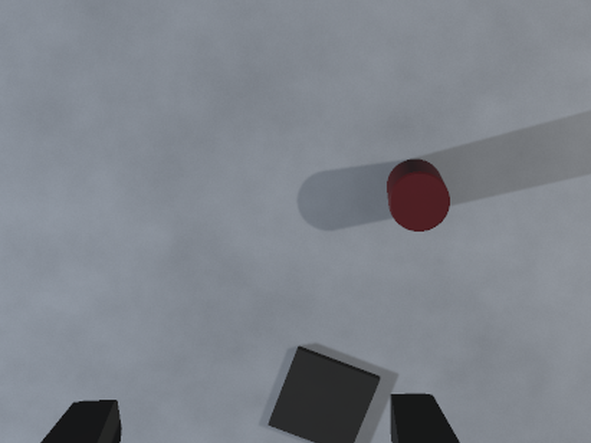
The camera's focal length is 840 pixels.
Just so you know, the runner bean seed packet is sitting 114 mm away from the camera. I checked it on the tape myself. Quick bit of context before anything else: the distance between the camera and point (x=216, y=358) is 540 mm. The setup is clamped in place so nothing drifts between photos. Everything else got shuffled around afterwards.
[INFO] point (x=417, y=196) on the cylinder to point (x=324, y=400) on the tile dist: 156 mm
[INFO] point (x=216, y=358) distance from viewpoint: 540 mm
